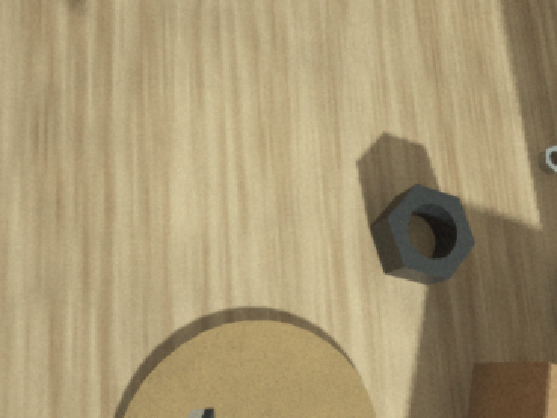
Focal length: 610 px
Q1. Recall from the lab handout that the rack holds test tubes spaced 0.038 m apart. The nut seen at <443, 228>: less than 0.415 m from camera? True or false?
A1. True

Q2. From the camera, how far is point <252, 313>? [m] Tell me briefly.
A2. Looks like 0.252 m.

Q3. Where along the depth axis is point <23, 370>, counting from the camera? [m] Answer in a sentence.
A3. Its depth is about 0.227 m.

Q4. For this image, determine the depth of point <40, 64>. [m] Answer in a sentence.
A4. Point <40, 64> sits about 0.255 m away.

